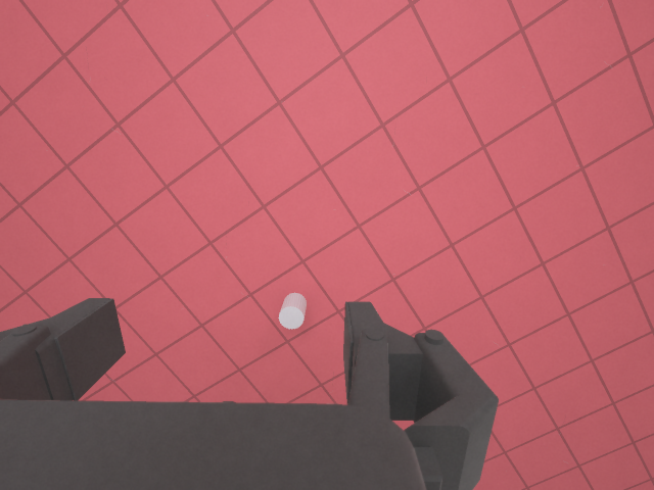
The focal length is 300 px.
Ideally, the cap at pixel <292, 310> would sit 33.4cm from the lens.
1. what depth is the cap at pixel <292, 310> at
24.2cm
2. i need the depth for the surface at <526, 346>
27.7cm
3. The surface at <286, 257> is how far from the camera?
25.9cm
